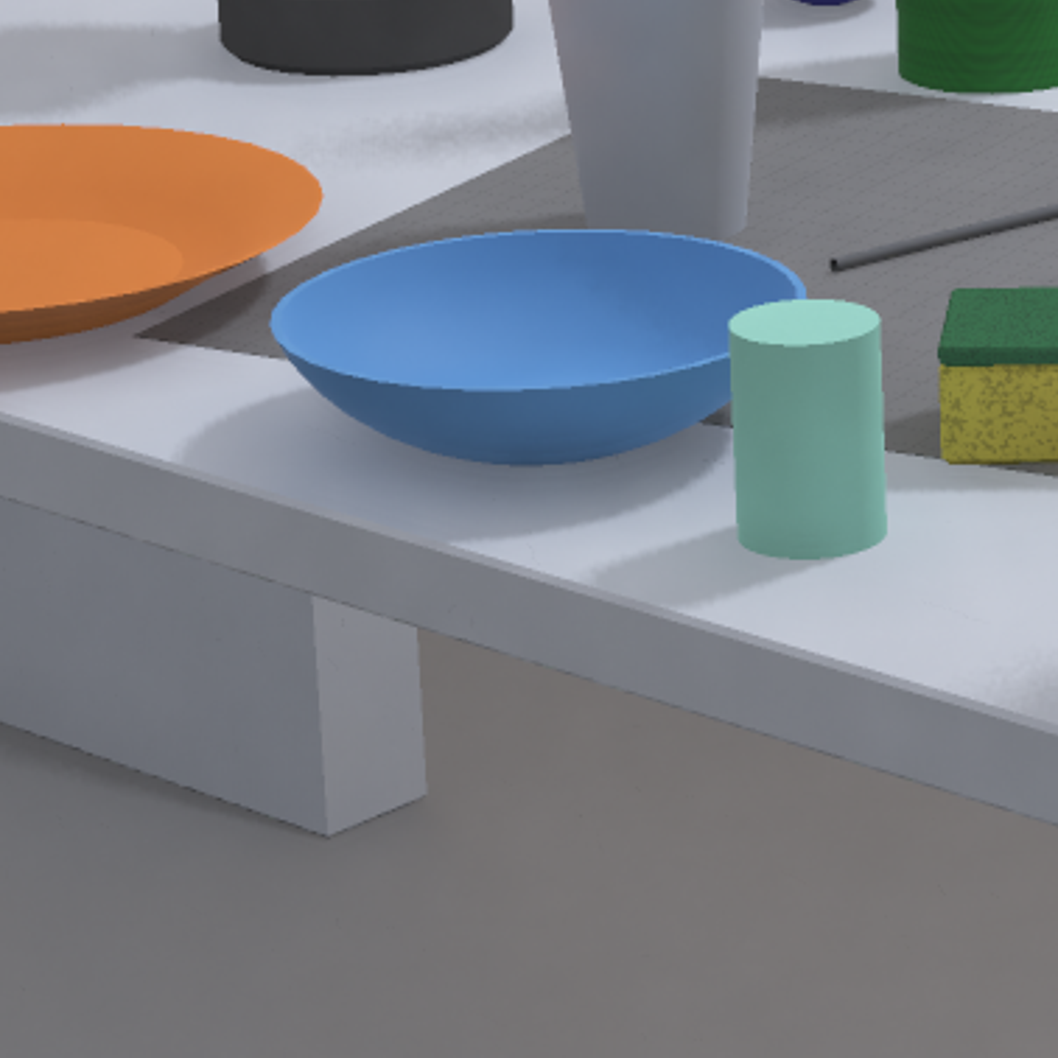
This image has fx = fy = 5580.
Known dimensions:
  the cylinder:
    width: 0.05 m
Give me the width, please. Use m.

0.05 m

